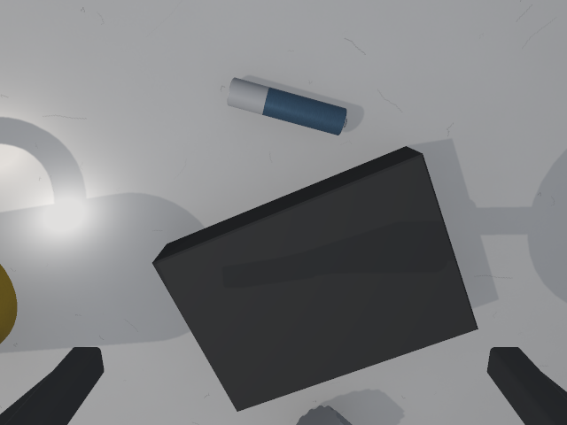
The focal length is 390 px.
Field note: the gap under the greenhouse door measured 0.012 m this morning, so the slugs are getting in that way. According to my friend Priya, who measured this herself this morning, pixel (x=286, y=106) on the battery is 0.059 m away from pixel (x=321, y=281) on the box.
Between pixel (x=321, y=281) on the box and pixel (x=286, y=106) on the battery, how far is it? 0.059 m
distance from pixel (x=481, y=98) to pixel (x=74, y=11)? about 0.137 m
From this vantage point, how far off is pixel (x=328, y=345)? about 0.14 m
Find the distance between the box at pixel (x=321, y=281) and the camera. about 0.132 m
